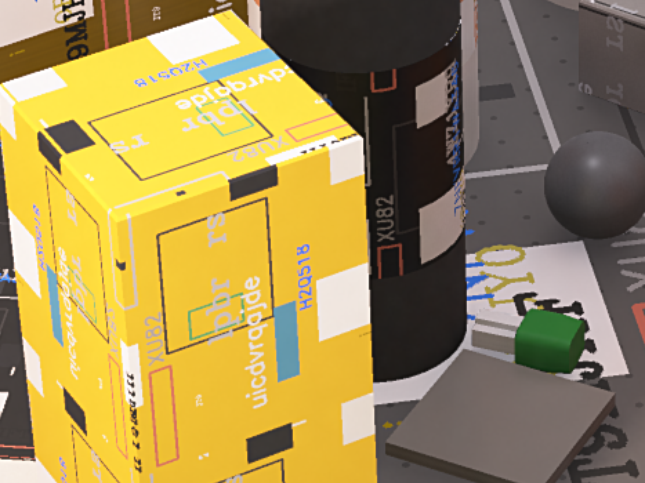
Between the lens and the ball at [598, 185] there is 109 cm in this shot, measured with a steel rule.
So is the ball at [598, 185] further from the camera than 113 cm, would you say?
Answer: Nope
